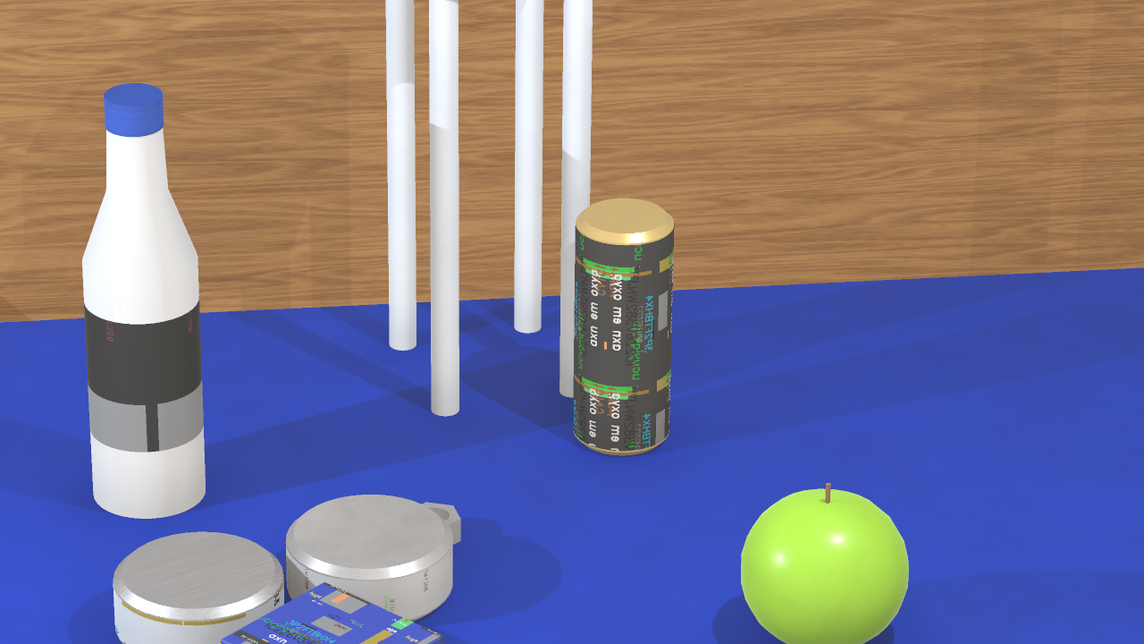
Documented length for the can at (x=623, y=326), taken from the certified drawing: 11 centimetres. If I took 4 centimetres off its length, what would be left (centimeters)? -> That would be 7 centimetres.
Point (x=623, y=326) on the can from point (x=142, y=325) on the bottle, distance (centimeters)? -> The direct distance between point (x=623, y=326) on the can and point (x=142, y=325) on the bottle works out to 21 centimetres.
